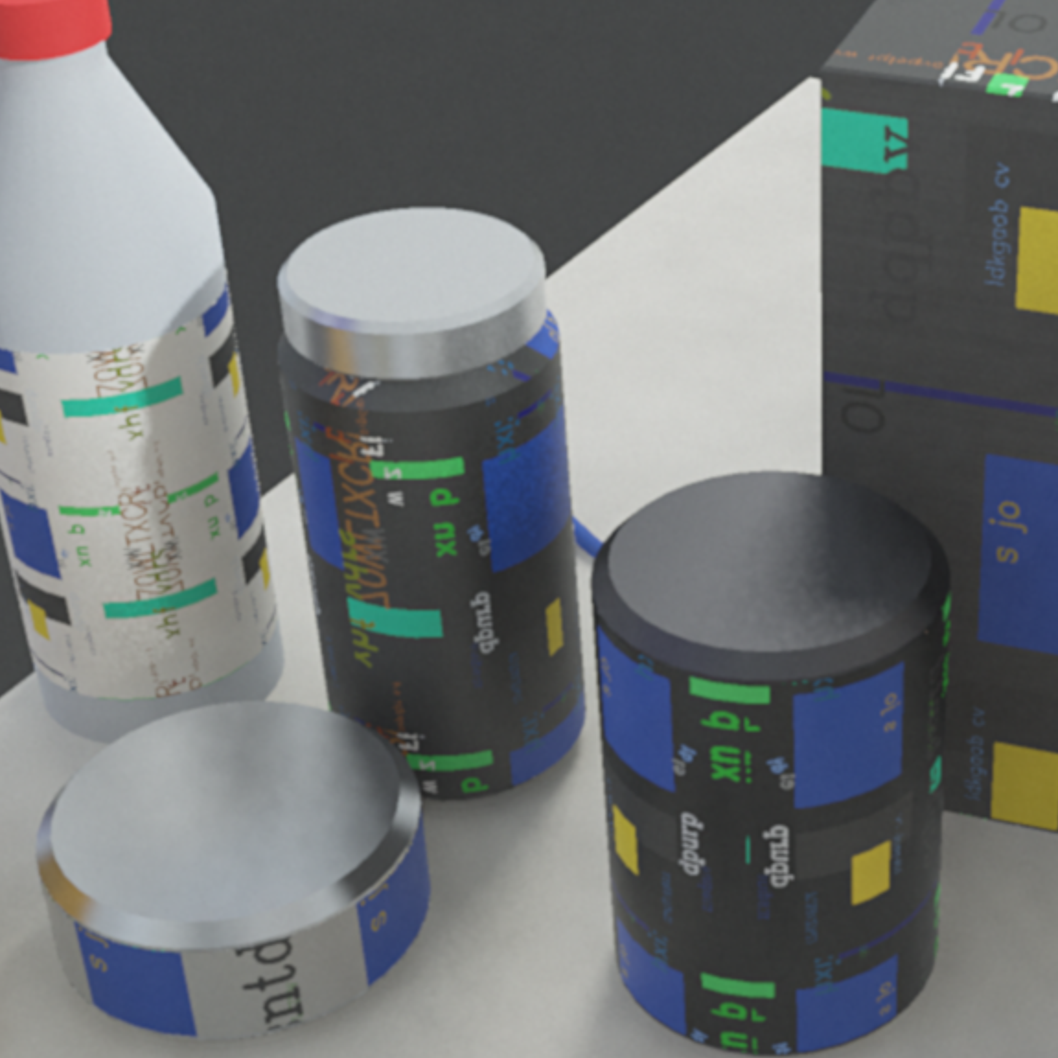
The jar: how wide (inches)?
2.5 in.
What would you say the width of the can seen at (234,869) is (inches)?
3.2 in.
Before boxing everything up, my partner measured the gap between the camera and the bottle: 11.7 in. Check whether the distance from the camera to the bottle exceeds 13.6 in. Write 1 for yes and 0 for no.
0
